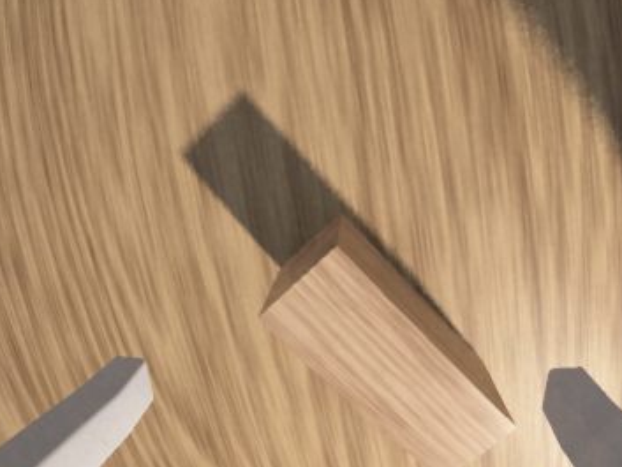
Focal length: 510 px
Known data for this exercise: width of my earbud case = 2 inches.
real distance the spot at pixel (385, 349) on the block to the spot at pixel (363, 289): 1.3 inches
